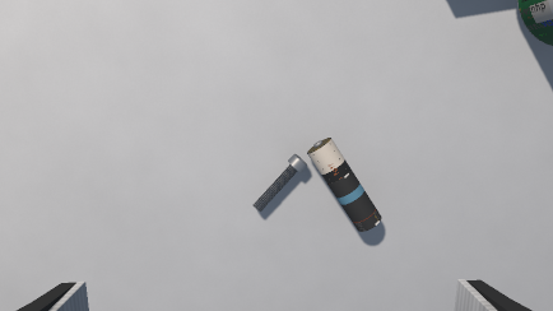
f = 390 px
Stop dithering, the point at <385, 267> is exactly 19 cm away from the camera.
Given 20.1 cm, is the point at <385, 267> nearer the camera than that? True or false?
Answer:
True
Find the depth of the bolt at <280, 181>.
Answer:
17.6 cm
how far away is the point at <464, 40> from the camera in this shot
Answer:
17.4 cm
